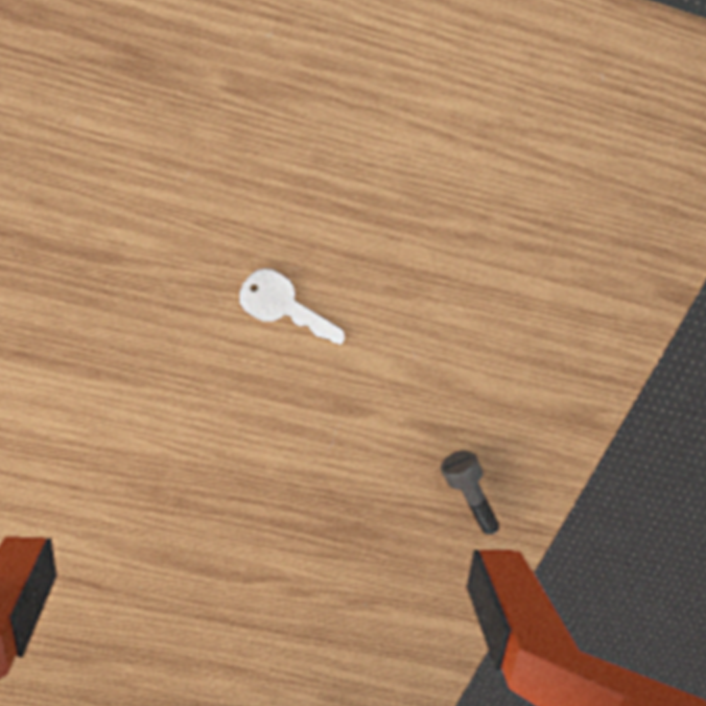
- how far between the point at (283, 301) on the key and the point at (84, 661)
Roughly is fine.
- About 0.26 m.
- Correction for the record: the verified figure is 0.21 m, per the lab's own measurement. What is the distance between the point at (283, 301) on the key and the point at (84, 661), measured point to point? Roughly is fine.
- 0.21 m.
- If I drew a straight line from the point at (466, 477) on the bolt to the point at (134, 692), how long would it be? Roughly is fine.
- About 0.2 m.
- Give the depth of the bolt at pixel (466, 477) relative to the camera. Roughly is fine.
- About 0.26 m.
